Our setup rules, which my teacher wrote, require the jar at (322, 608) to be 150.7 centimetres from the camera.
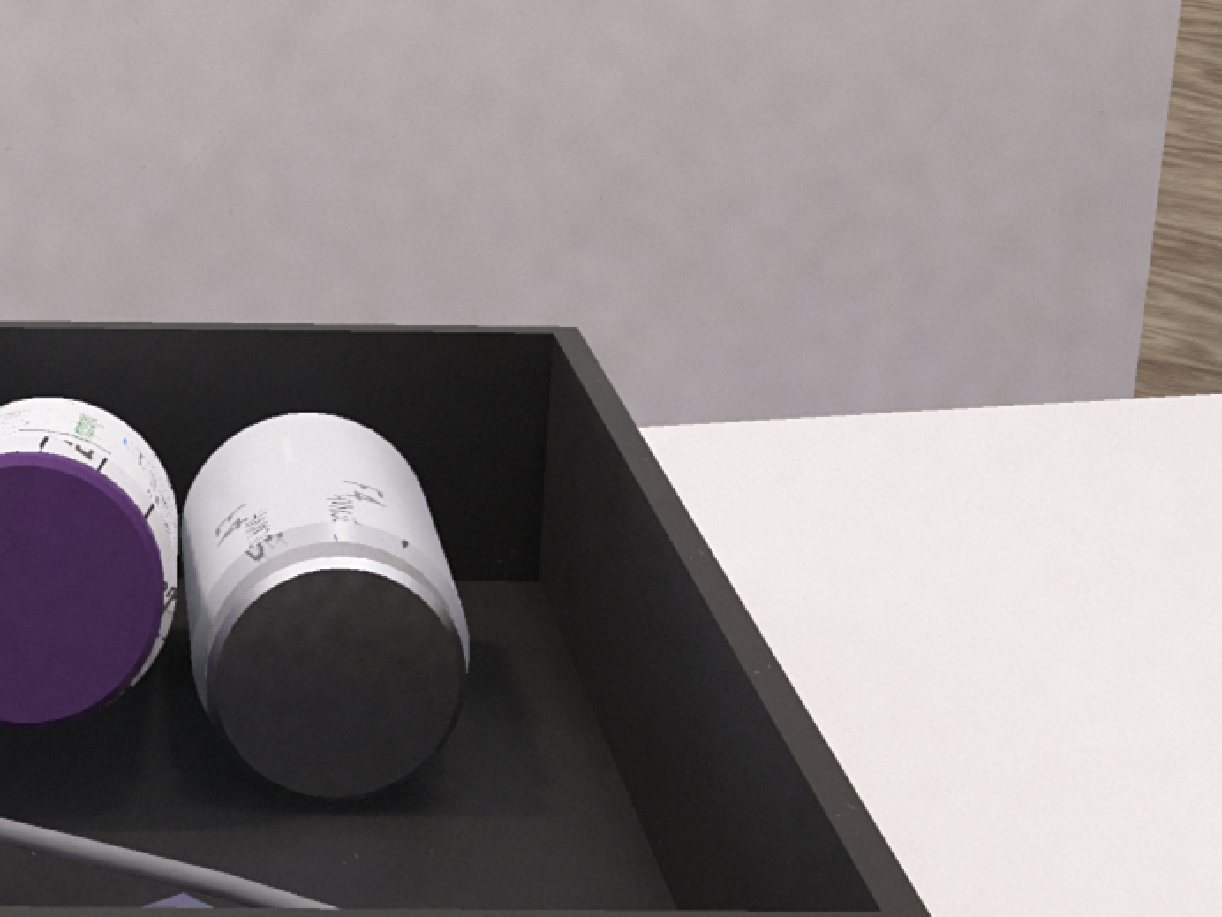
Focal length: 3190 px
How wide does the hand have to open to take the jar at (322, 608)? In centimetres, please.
6.2 centimetres
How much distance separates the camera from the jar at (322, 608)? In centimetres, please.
71.9 centimetres
